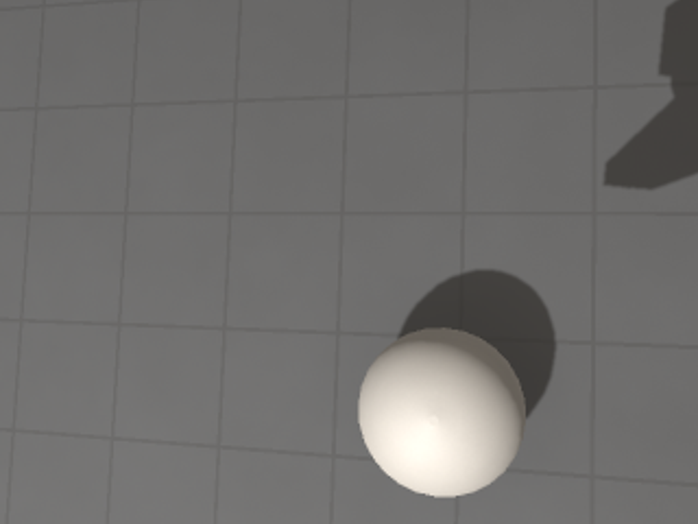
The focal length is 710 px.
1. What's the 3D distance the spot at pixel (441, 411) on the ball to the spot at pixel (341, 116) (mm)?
133 millimeters
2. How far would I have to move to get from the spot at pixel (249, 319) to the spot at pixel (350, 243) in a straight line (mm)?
52 millimeters
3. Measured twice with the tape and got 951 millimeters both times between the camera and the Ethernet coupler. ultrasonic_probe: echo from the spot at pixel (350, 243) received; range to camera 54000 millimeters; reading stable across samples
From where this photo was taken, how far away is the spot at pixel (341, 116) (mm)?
293 millimeters
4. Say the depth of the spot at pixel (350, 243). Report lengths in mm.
I think there's been a mix-up: it looks like 287 millimeters, not 54000 millimeters.
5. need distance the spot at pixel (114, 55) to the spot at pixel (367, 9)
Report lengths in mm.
115 millimeters
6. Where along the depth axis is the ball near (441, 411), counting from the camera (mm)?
218 millimeters
